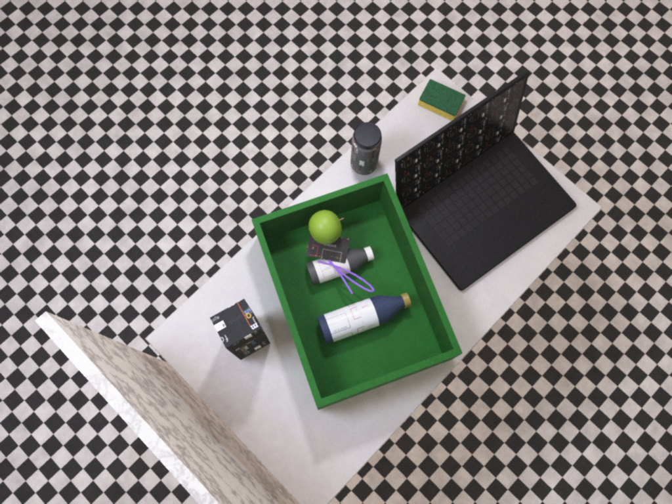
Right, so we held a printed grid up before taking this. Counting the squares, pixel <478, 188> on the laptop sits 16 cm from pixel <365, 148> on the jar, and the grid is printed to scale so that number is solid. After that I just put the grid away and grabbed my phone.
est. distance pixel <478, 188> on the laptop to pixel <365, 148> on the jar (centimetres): 16
